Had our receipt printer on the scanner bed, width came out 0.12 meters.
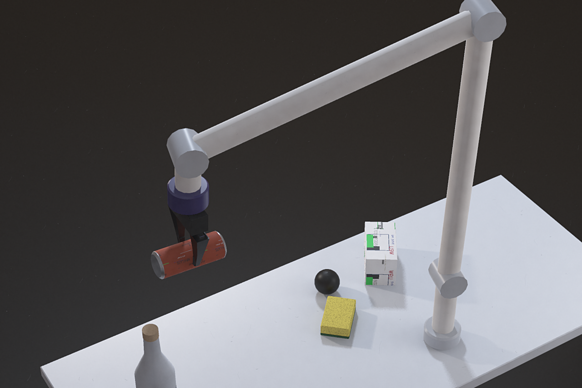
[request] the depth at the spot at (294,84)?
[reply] roughly 4.71 meters
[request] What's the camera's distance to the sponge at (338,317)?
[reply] roughly 2.68 meters
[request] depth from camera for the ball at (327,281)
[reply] roughly 2.74 meters
